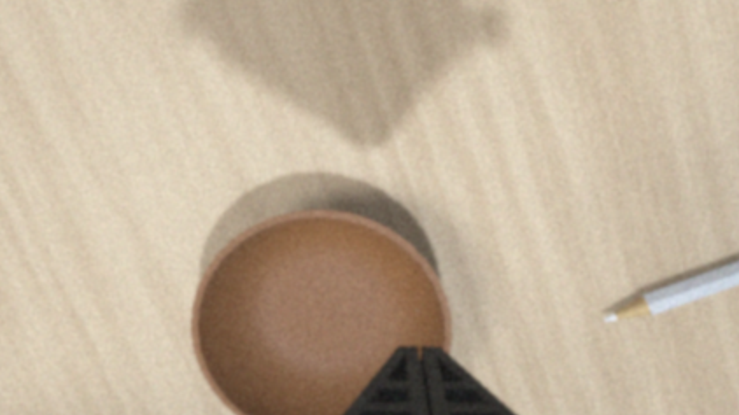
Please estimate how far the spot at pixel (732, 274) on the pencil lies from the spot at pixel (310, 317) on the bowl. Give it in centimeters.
19.1
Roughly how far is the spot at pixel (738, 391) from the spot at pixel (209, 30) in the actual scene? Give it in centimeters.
29.8
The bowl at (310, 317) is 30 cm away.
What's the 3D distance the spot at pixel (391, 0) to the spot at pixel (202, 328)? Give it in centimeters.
16.2
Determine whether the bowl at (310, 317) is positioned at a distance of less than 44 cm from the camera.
yes
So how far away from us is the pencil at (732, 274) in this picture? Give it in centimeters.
28.1
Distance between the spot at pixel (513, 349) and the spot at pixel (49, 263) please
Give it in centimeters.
22.5
